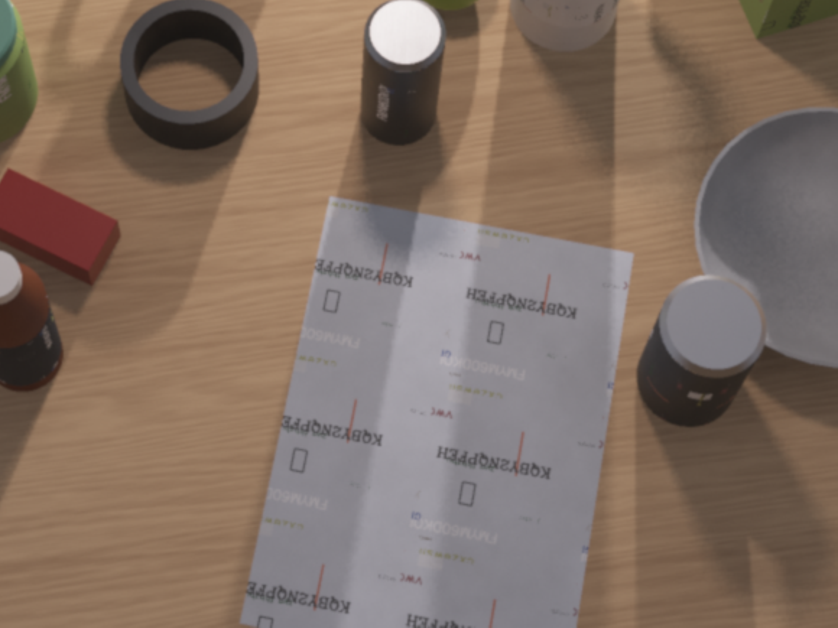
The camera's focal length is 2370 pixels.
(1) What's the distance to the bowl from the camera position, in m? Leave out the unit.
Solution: 1.61
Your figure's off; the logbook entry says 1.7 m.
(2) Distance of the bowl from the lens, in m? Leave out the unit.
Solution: 1.7
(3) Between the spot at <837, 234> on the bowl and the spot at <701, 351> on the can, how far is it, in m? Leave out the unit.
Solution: 0.22
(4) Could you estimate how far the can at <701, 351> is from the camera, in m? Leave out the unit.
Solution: 1.54
